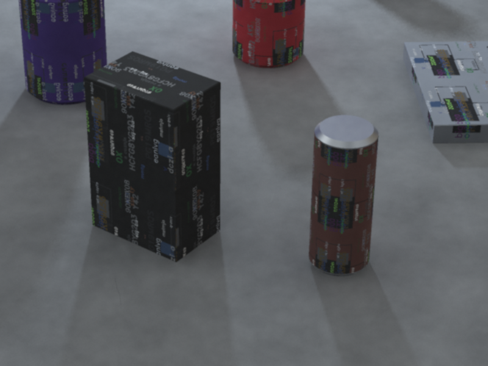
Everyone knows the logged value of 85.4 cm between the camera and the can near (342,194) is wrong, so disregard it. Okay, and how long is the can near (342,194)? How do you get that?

Distance from the camera ≈ 113.2 cm
Opposite edges: (338, 276), (347, 115)
Size in pixels = √((347 - 338)² + (276 - 115)²) = 161 px
Focal length ≈ 1340 px
Physical size = distance from the camera · size in pixels / focal length = 113.2 · 161 / 1340 = 13.6 cm
